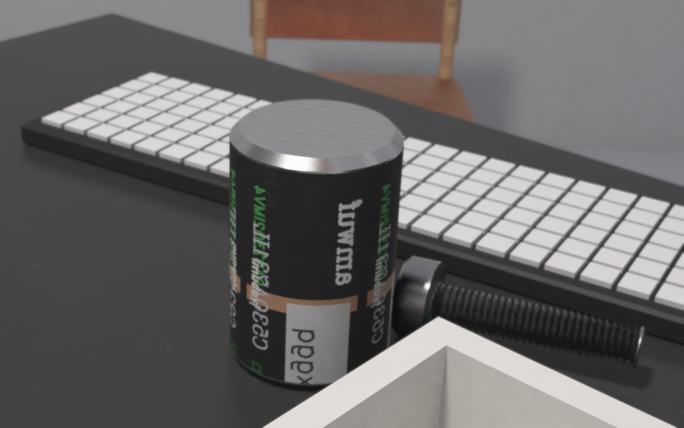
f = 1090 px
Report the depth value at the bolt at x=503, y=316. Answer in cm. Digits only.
49.6
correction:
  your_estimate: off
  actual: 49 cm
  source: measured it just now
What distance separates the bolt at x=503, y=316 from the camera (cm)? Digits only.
49
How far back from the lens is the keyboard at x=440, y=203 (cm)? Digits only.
60.9
